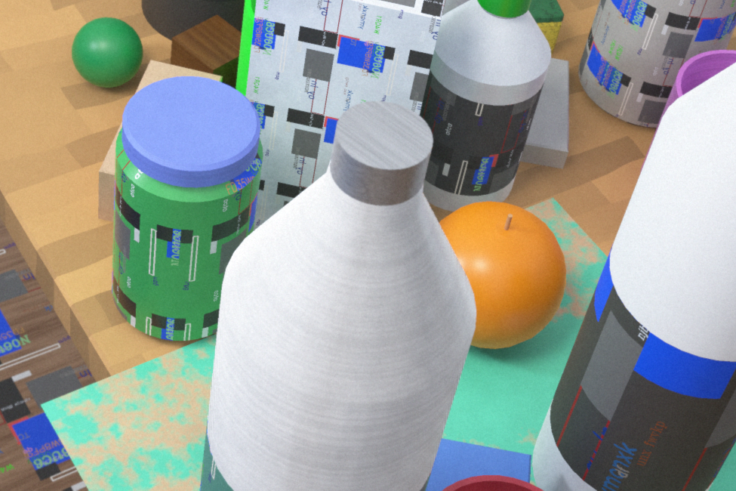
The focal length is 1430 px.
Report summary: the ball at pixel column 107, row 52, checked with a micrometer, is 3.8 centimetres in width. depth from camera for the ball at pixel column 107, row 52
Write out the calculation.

Physical size ≈ 3.8 cm (from the question)
Edges: (72, 52), (143, 52)
Size in the image = 143 − 72 = 71 px
Distance = focal length × physical size / size in the image = 1430 × 3.8 / 71 = 76.5 cm
